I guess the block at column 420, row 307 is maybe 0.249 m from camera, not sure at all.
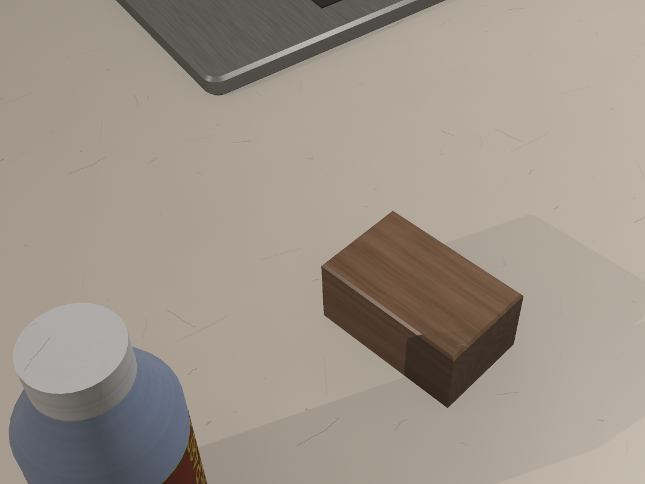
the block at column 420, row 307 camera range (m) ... 0.355
